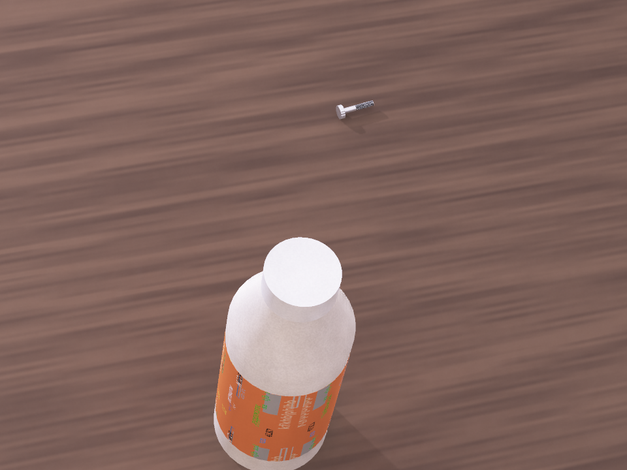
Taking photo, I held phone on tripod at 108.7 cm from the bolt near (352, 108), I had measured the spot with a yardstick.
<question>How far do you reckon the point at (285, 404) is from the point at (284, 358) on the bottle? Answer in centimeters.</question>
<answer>4.4 cm</answer>
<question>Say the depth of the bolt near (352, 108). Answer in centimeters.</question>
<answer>108.7 cm</answer>
